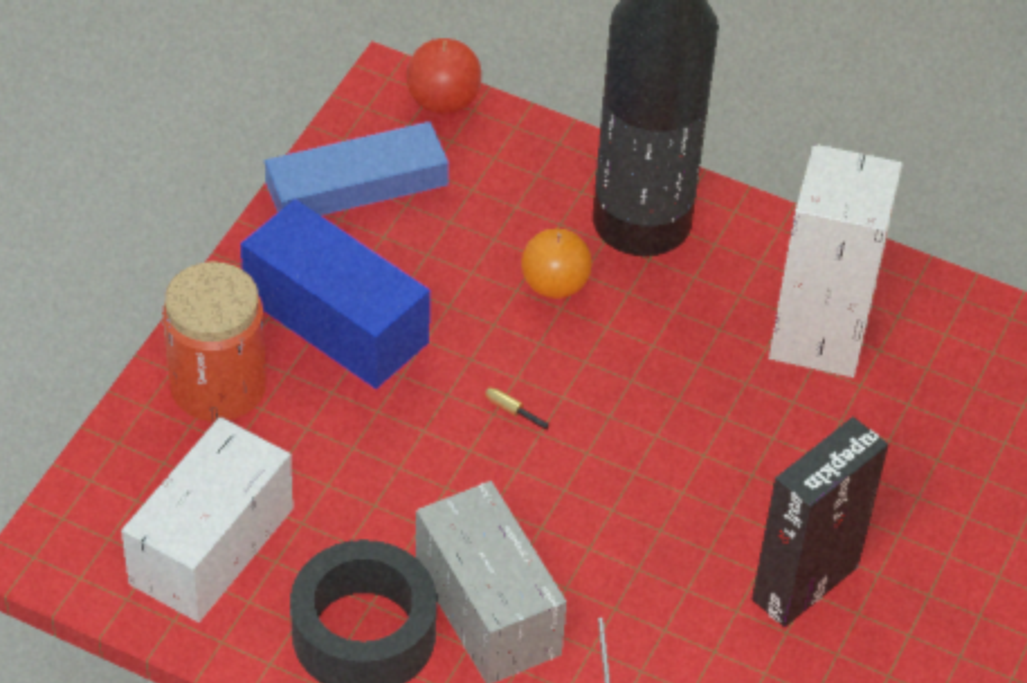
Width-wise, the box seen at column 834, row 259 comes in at 0.07 m.
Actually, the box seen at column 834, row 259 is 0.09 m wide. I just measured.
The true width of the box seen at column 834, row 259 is 0.09 m.
